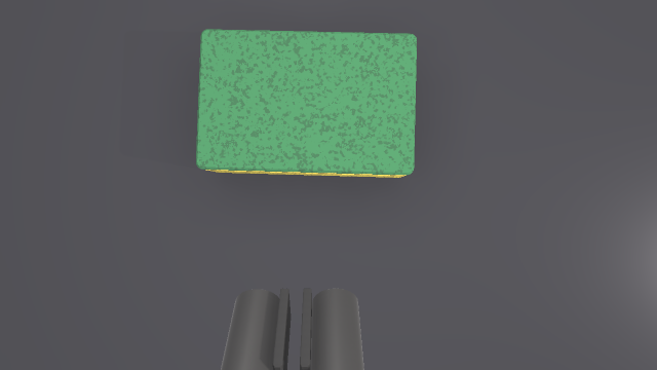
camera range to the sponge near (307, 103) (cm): 19.8
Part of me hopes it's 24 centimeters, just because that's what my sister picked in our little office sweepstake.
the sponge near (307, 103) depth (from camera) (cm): 19.8
